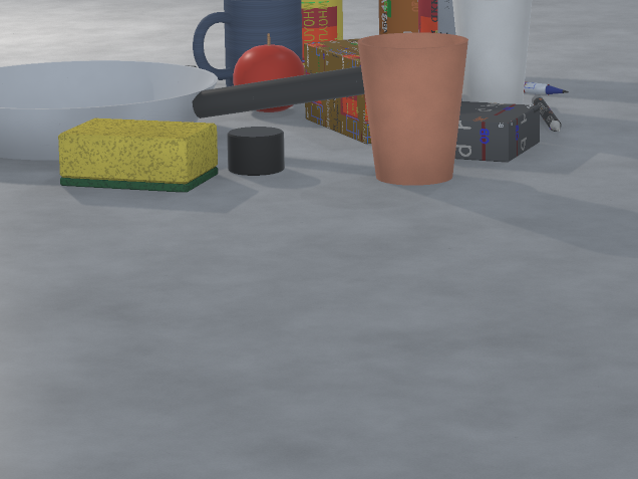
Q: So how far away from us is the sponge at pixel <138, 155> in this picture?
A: about 1.45 m
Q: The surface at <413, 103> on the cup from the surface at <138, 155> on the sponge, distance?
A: about 0.2 m
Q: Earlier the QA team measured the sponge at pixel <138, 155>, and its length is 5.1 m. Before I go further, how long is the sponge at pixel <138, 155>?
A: That 5.1 m doesn't fit this picture. I'd estimate 0.12 m.
